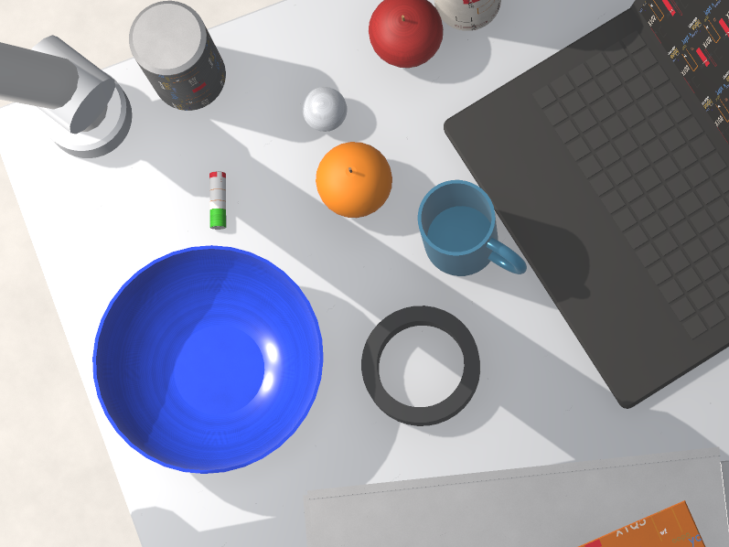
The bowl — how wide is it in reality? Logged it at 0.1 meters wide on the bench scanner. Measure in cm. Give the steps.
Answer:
Real size = 10.0 cm (from the question)
Answer: 10.0 cm
